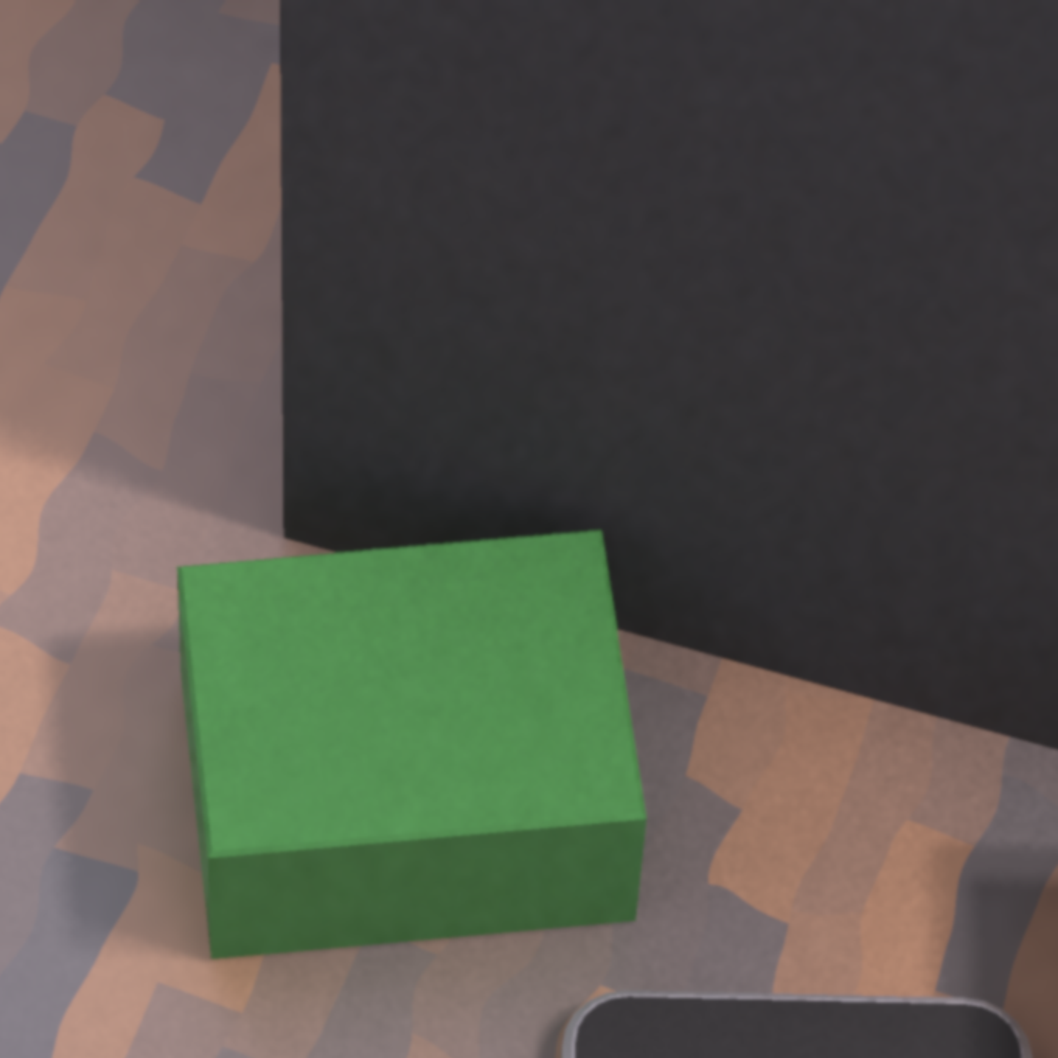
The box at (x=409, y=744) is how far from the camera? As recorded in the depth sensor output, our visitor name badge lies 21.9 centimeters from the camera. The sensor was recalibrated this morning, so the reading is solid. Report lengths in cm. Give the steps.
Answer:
True size ≈ 7.1 cm
Endpoints: (190, 763), (631, 723)
Apparent size = √((631 − 190)² + (763 − 723)²) = 443 px
Focal length ≈ 5430 px
Depth = focal length × true size / apparent size = 5430 × 7.1 / 443 = 87.0 cm
